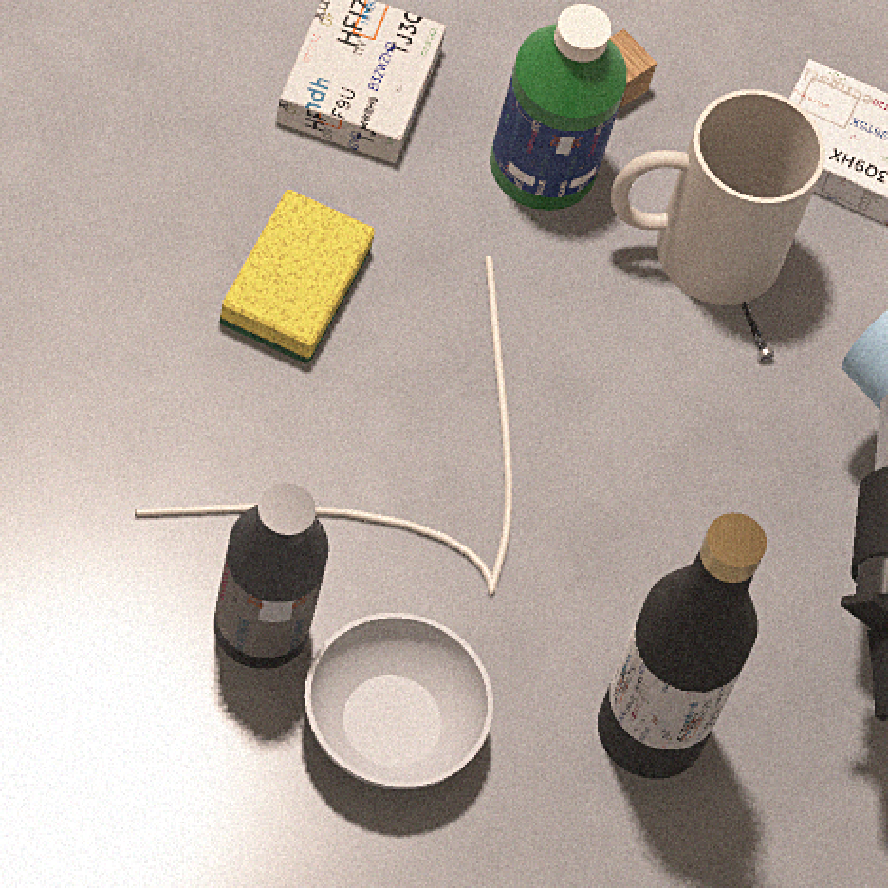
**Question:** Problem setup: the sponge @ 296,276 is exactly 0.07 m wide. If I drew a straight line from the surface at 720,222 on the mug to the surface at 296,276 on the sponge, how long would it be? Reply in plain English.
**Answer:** Straight line: 0.28 m.

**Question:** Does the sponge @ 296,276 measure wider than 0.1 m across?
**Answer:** No.

